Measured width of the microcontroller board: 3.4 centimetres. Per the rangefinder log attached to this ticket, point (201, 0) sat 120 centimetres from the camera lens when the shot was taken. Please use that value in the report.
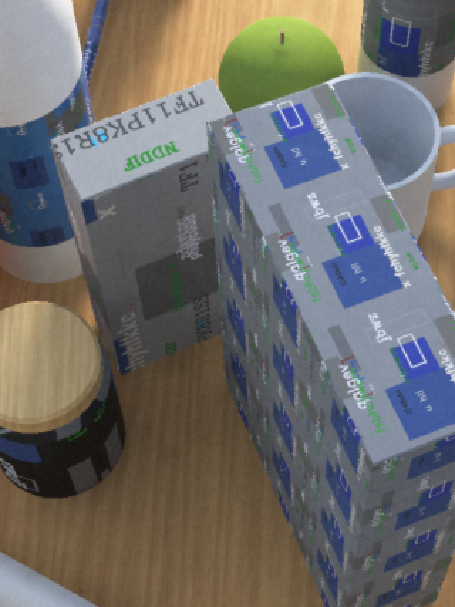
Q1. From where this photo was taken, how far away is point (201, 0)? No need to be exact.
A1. 120 centimetres

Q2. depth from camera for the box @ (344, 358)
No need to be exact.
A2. 66 centimetres

